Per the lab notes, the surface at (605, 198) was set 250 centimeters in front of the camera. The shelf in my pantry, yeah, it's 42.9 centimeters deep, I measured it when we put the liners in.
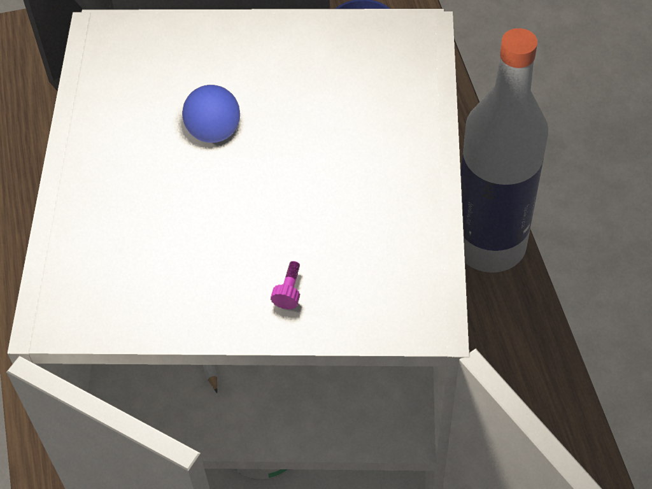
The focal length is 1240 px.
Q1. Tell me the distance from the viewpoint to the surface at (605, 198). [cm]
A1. Relative to the camera, the surface at (605, 198) sits at a depth of 250 centimeters.

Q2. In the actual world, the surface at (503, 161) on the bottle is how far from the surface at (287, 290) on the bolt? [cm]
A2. Between the surface at (503, 161) on the bottle and the surface at (287, 290) on the bolt, the distance is 37.6 centimeters.

